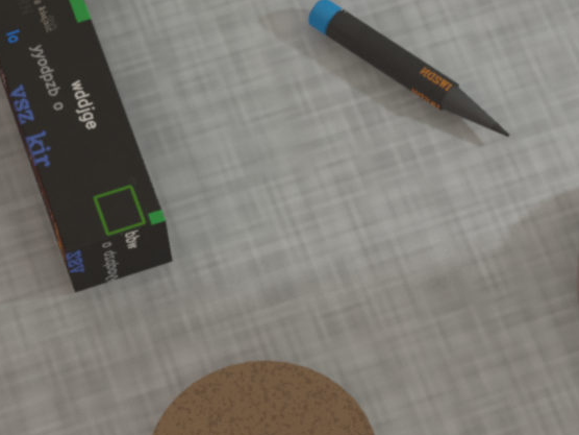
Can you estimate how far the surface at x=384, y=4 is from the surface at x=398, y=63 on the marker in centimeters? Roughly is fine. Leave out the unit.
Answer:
4
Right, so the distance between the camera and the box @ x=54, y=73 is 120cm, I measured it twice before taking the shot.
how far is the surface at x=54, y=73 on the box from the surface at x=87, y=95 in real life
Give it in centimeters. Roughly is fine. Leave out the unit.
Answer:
2
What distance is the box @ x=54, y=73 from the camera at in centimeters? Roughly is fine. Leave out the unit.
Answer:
120
